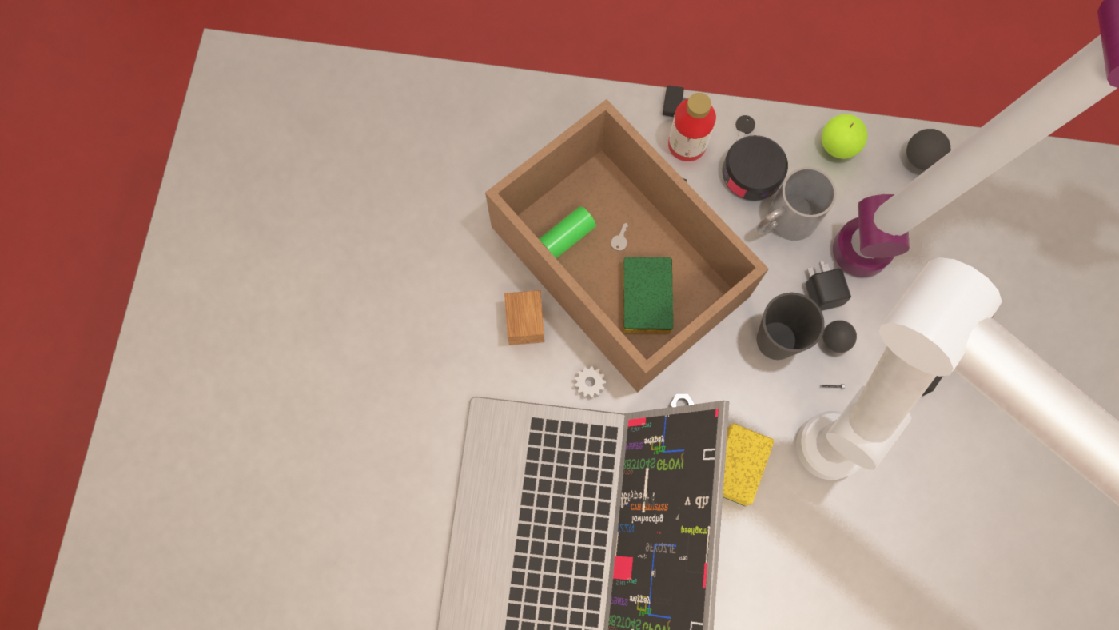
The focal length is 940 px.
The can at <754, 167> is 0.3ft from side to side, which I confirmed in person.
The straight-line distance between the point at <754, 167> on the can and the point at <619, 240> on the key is 0.7ft.
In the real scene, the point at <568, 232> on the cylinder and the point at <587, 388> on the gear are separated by 0.7ft, point to point.
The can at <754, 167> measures 0.3ft across.
